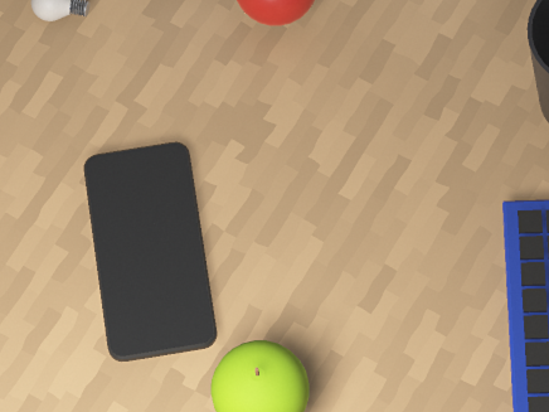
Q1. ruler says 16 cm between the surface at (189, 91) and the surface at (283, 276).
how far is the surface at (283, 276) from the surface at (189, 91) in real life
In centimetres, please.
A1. 16 cm.

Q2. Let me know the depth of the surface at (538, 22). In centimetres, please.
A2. About 173 cm.

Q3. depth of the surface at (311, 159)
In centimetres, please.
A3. About 180 cm.

